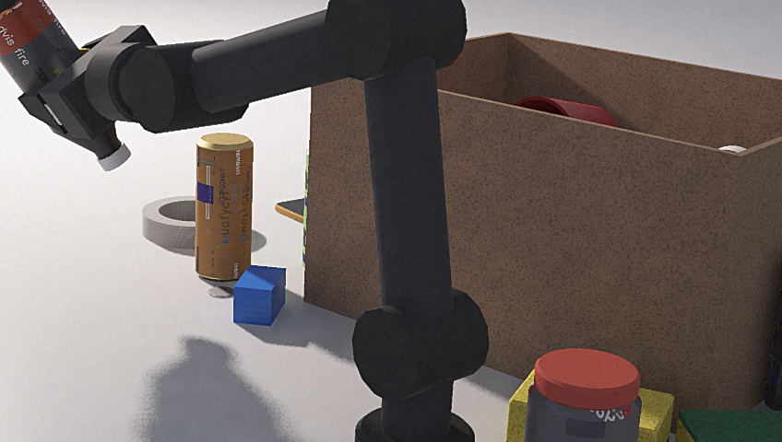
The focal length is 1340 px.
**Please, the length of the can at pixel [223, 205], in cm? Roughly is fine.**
around 14 cm

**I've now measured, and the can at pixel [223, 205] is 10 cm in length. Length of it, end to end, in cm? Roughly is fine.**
It's 10 cm long.

